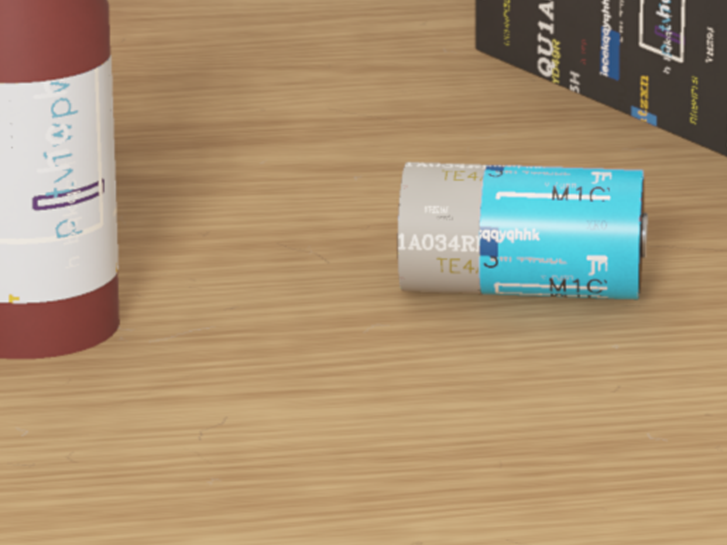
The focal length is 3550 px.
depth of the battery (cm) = 89
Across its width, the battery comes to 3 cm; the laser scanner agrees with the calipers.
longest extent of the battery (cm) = 6
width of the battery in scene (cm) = 3
